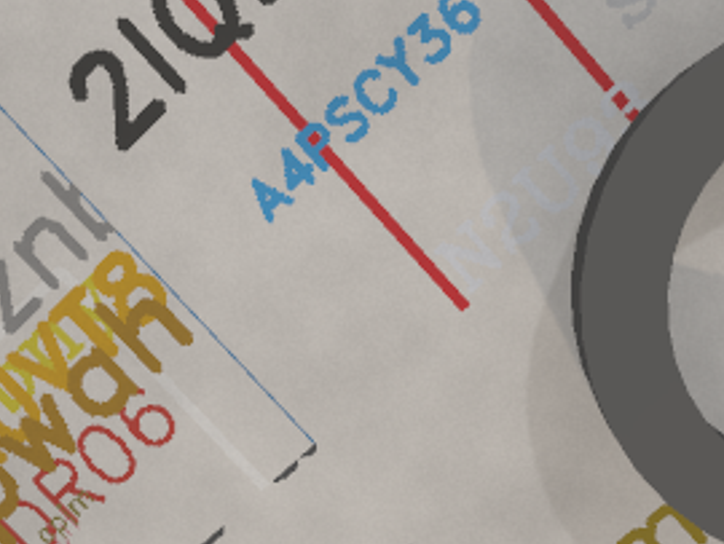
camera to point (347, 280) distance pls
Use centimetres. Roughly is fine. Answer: About 21 centimetres from the camera.
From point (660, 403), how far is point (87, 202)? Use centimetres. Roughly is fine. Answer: It's about 13 centimetres.
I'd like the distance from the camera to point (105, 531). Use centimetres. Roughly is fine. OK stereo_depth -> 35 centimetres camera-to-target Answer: That's 35 centimetres.
